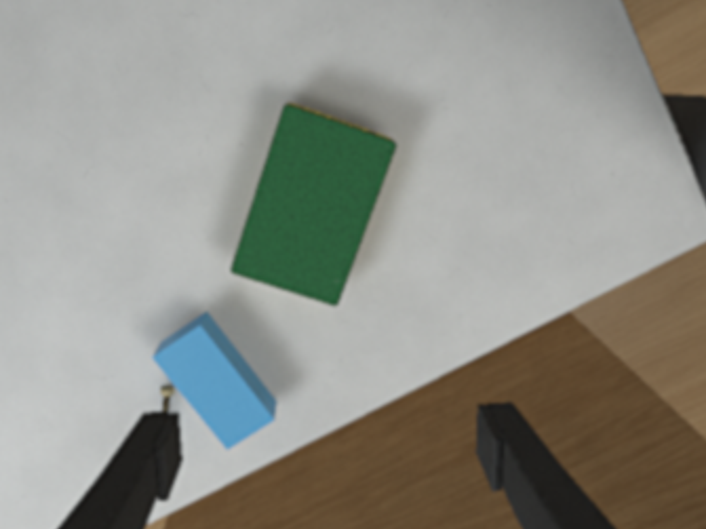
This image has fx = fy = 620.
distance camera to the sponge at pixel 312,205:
0.37 m
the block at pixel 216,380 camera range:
0.41 m
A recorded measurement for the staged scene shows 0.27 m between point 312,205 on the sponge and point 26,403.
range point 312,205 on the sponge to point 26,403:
0.27 m
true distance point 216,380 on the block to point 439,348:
0.17 m
